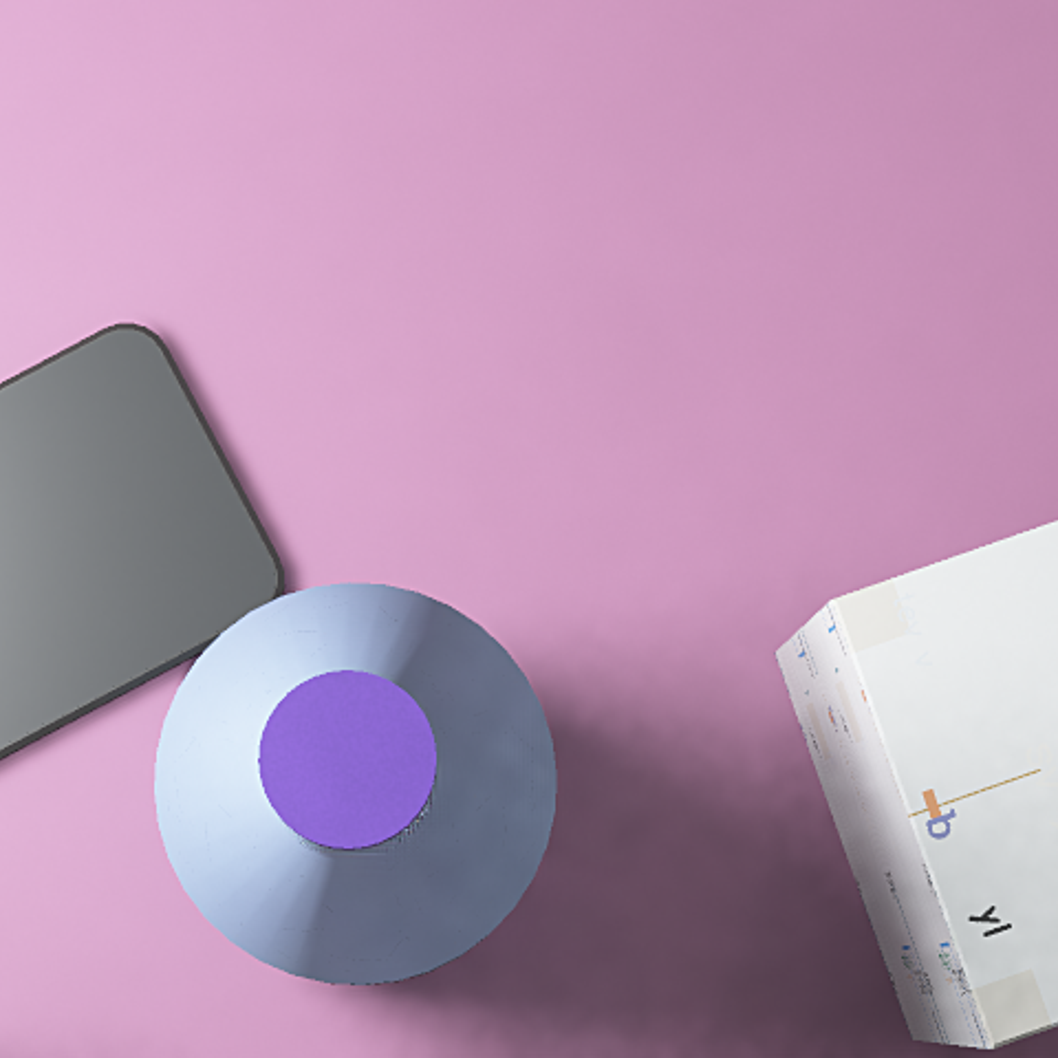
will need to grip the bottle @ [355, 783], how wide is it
Roughly 7.5 cm.
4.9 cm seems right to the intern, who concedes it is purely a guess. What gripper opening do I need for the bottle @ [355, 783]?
I'd put it at 7.5 cm.
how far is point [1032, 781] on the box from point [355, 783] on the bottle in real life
About 17.9 cm, straight-line.
